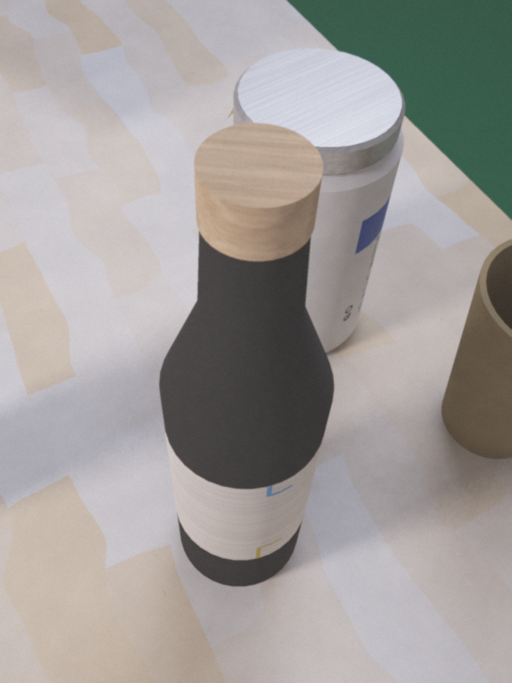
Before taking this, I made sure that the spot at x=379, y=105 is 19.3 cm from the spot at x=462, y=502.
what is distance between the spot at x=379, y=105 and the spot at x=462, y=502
19.3 cm.
